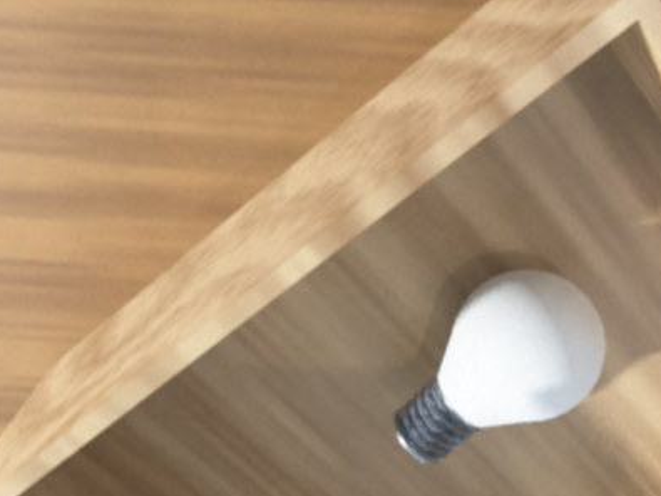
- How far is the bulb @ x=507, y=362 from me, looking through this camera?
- 0.114 m.
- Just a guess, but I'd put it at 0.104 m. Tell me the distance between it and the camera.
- 0.114 m.
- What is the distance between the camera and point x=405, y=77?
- 0.12 m.
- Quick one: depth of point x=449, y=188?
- 0.129 m.
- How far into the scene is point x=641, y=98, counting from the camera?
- 0.119 m.
